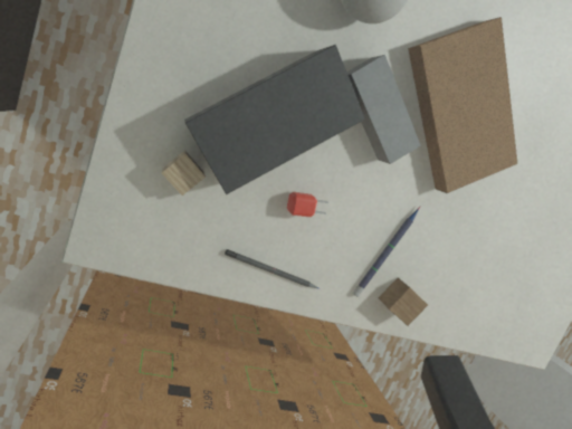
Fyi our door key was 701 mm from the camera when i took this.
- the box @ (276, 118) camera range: 359 mm
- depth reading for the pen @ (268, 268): 450 mm
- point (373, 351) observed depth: 1726 mm
